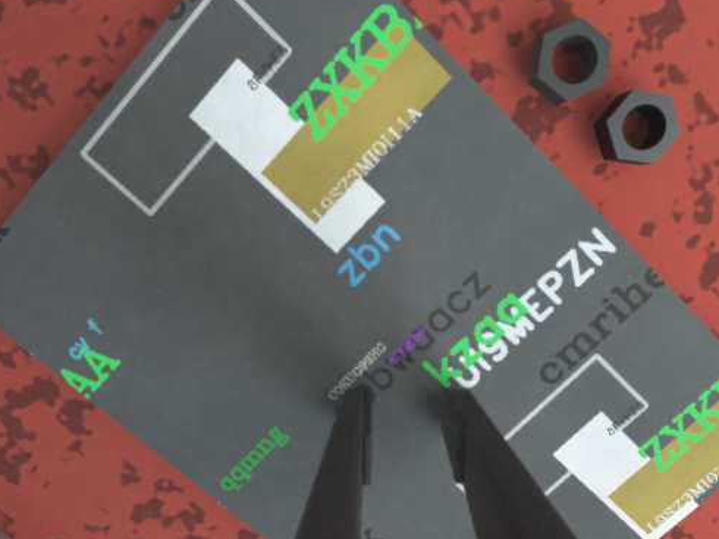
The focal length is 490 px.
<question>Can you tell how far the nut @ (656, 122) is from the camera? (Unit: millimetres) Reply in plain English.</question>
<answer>Measured from the camera, the nut @ (656, 122) is 143 mm away.</answer>
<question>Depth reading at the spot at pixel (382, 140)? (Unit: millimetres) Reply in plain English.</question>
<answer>The distance from the camera to the spot at pixel (382, 140) is 144 mm.</answer>
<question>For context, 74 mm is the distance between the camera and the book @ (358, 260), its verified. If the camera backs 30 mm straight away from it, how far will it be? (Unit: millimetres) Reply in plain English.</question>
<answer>That comes to 104 mm.</answer>
